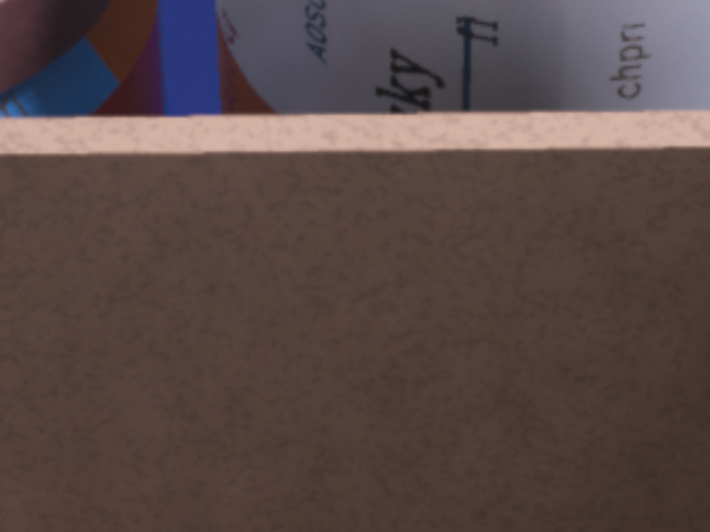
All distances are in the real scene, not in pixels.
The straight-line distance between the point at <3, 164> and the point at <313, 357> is 3 cm.
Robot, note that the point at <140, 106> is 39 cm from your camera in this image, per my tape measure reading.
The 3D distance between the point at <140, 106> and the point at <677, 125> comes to 9 cm.
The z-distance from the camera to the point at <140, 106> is 39 cm.
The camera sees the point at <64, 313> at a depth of 33 cm.
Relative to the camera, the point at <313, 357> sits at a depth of 34 cm.
